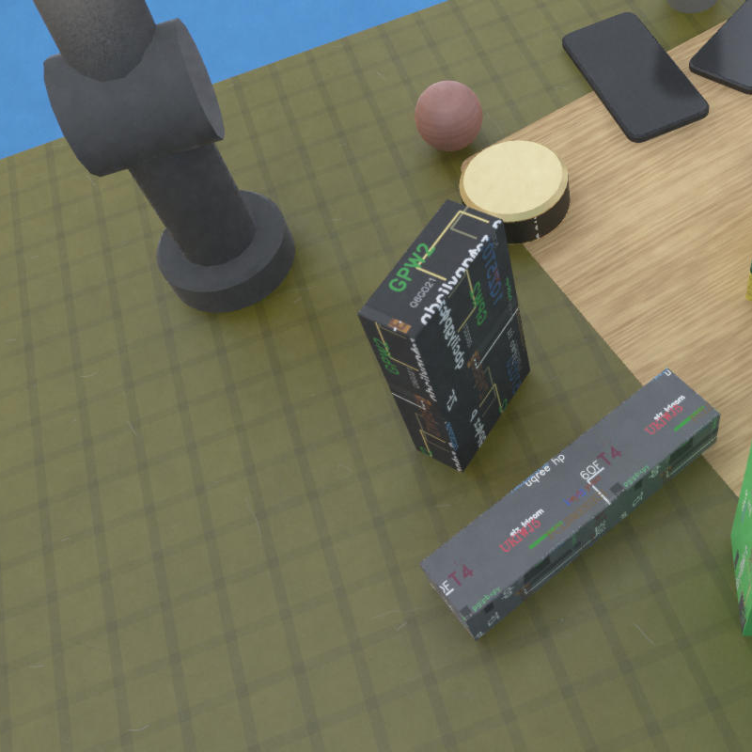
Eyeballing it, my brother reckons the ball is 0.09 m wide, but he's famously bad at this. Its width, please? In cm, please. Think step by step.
Depth ≈ 74.7 cm
Endpoints: (415, 116), (481, 116)
Size in pixels = 481 - 415 = 66 px
Focal length ≈ 920 px
True size = depth * size in pixels / focal length = 74.7 * 66 / 920 = 5.4 cm
